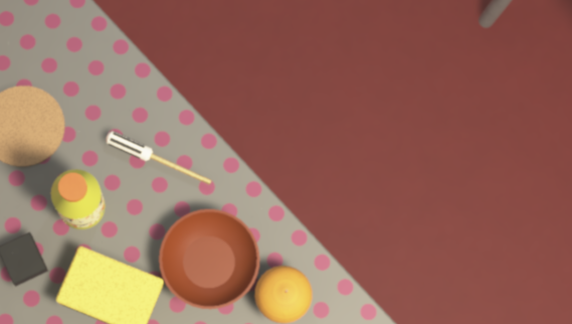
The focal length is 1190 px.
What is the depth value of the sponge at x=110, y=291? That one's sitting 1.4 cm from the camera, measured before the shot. It looks closer to 1.4 m, so I'd double-check that 1.4 cm.
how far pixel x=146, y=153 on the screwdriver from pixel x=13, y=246 0.2 m
